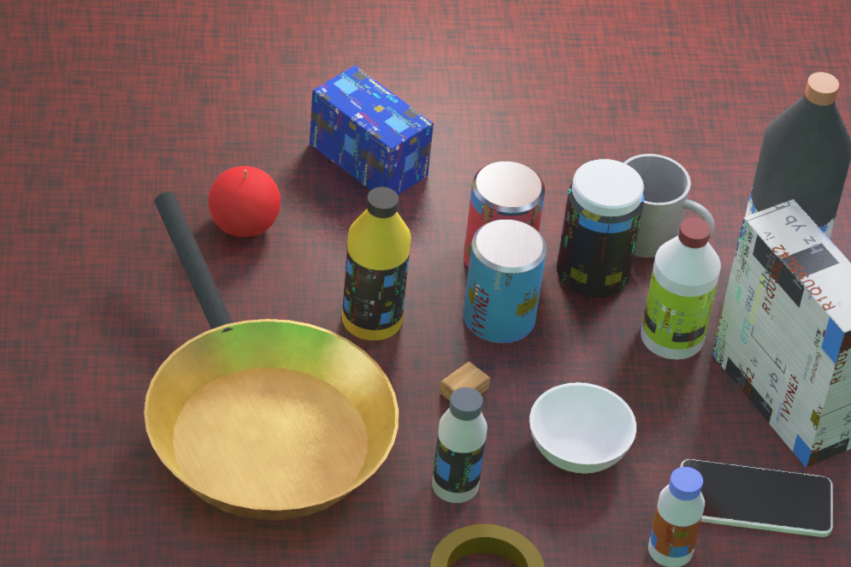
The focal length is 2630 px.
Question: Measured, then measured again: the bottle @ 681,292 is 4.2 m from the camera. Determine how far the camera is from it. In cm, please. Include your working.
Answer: Depth ≈ 420.0 cm (from the question)
No estimate is needed, so the answer is 420.0 cm.
